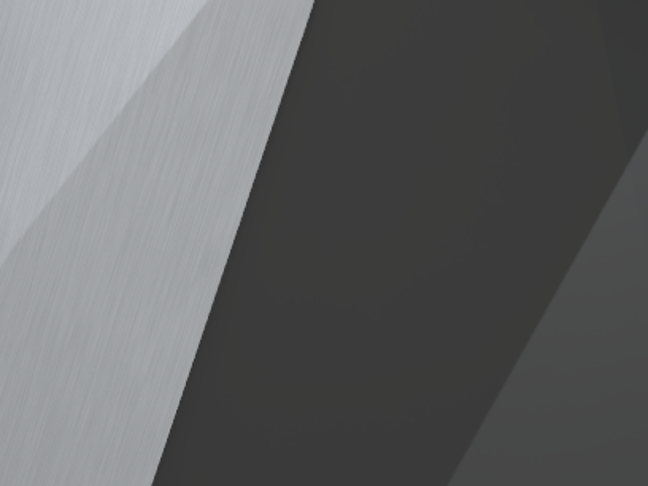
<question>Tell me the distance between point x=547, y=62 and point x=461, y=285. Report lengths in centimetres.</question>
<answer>4.5 cm</answer>
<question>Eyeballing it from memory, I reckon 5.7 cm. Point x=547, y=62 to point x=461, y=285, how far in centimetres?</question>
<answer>4.5 cm</answer>
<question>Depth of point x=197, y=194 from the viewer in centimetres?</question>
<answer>14.5 cm</answer>
